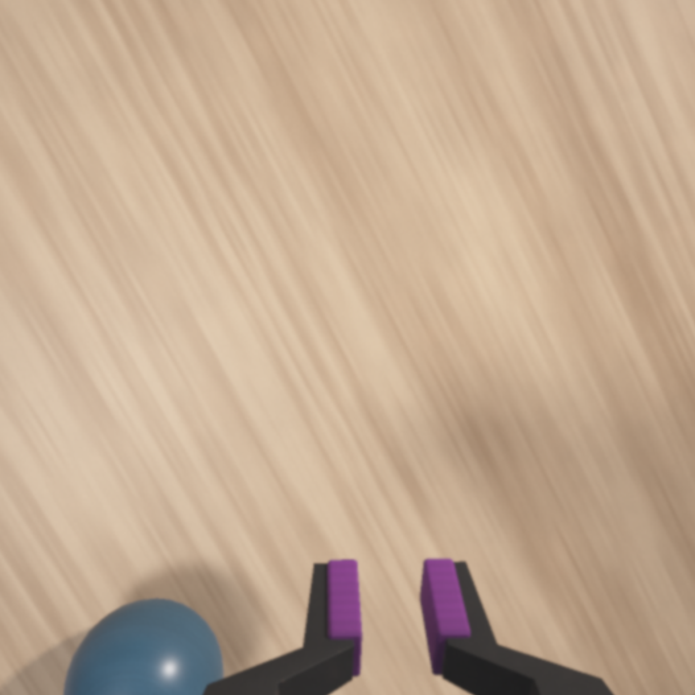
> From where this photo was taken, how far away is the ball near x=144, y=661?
approx. 20.4 cm
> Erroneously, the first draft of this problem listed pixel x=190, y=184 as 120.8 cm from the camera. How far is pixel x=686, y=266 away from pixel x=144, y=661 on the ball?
approx. 25.6 cm
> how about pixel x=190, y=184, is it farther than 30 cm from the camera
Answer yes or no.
no
